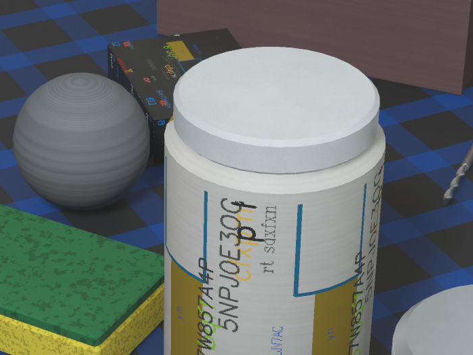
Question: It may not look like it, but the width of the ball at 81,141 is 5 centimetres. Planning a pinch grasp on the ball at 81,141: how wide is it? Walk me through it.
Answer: Actual size = 5.0 cm (as stated)
So the width is 5.0 cm.
